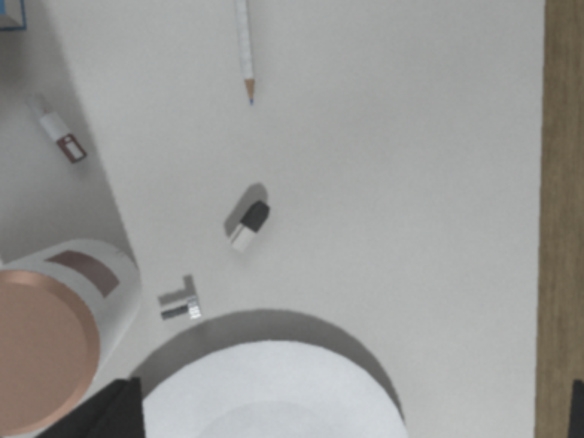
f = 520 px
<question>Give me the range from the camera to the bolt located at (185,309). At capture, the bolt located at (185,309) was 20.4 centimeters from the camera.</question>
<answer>20.4 centimeters</answer>
